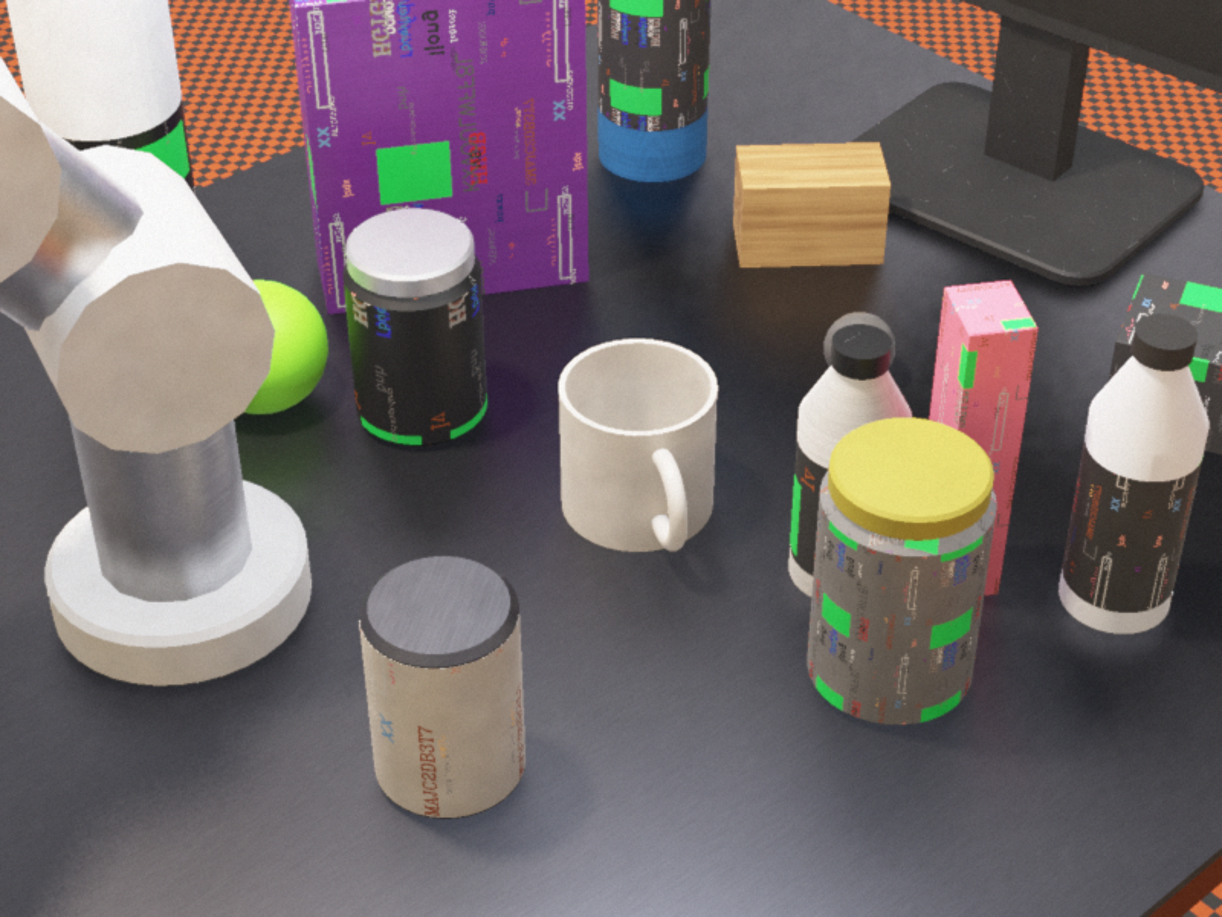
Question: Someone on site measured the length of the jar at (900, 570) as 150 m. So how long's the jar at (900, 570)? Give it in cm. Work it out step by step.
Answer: 150 m can't be right, so I'll go by the picture.
Distance from the camera ≈ 105.7 cm
Edges: (876, 722), (920, 418)
Apparent span = √((920 - 876)² + (722 - 418)²) = 307 px
Focal length ≈ 2150 px
Real span = distance from the camera × apparent span / focal length = 105.7 × 307 / 2150 = 15.1 cm
